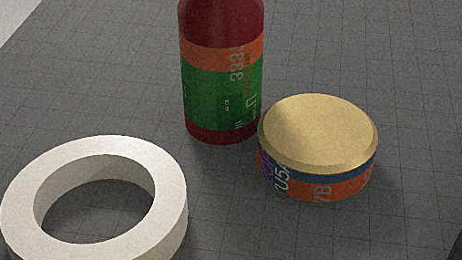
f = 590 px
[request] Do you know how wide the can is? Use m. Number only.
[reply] 0.08
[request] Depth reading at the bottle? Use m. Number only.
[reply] 0.395
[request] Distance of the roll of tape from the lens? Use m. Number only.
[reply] 0.337
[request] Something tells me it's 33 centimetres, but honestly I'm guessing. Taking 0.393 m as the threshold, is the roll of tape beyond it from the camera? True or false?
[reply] False
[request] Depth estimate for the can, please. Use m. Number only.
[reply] 0.398
